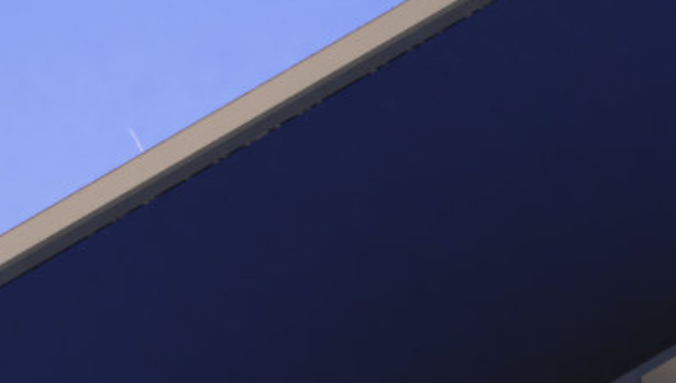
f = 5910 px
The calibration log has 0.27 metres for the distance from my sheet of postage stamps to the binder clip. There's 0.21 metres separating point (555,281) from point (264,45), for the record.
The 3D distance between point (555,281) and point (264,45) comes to 0.21 metres.
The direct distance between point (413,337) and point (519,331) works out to 0.04 metres.
